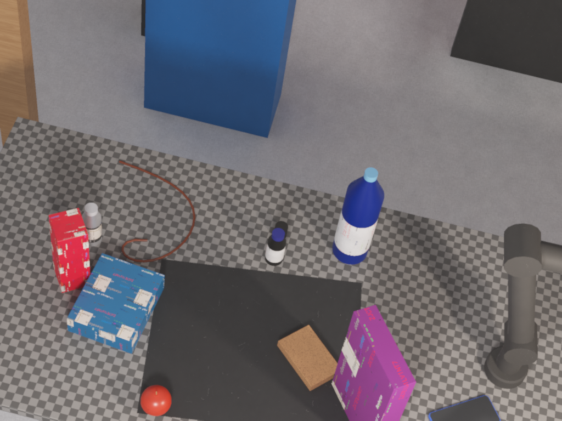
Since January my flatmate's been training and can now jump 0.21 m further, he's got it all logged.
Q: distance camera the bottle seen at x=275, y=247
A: About 2.73 m.
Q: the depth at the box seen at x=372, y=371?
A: About 2.35 m.
